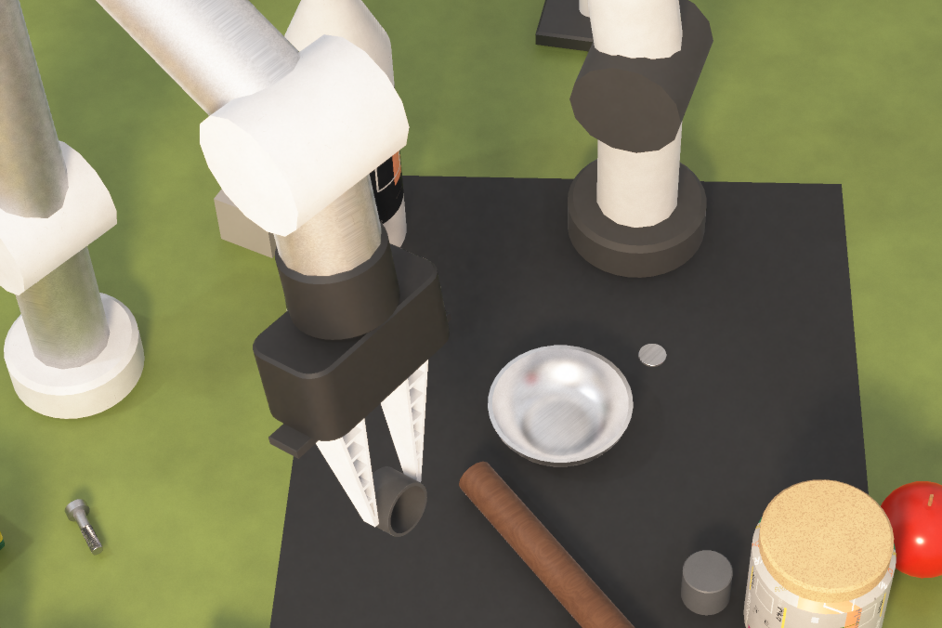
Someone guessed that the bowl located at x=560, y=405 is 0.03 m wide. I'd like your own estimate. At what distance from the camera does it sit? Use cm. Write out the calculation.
Real size ≈ 9.8 cm
Endpoints: (488, 405), (632, 405)
Size in the image = 632 − 488 = 144 px
Focal length ≈ 2050 px
Depth = focal length × real size / size in the image = 2050 × 9.8 / 144 = 139.5 cm
